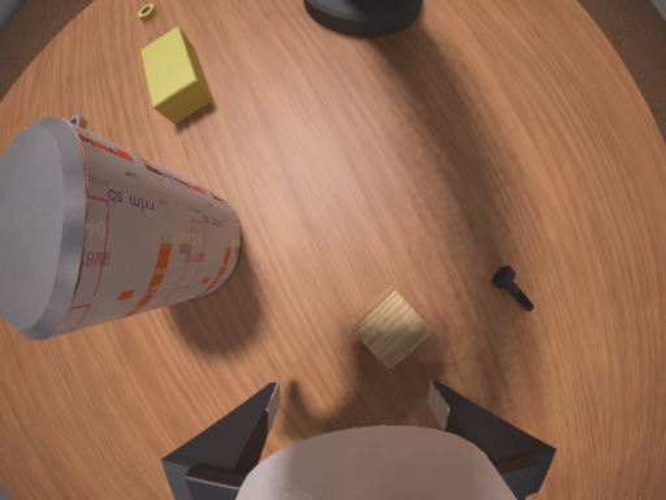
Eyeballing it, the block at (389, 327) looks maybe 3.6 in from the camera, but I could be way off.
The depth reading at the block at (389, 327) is 5.4 in.
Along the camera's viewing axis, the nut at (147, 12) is 6.6 in out.
